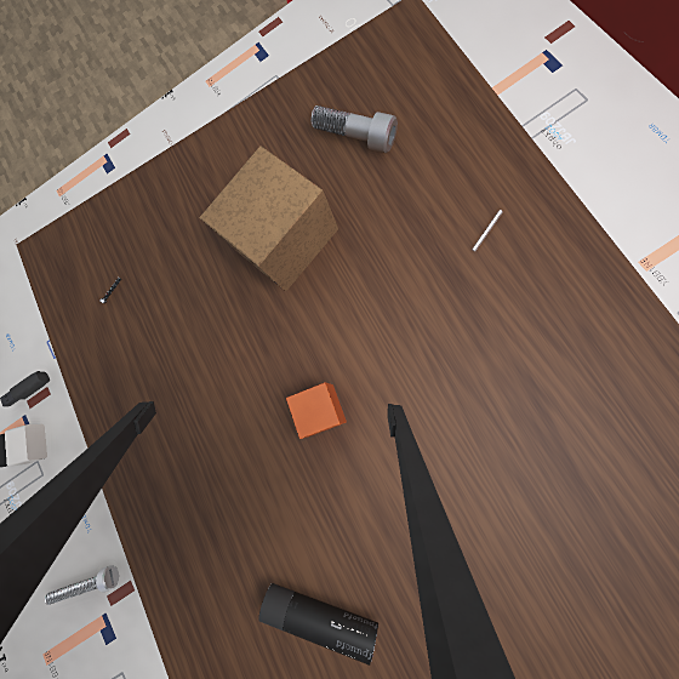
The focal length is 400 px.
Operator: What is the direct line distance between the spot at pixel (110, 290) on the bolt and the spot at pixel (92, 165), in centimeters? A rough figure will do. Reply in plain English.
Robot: The Euclidean distance from the spot at pixel (110, 290) on the bolt to the spot at pixel (92, 165) measures 12 centimeters.
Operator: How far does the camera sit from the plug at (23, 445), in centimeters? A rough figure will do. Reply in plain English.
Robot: The depth at the plug at (23, 445) is 29 centimeters.
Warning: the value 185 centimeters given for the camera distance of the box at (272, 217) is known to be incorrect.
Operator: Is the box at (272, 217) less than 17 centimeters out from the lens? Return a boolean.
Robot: False
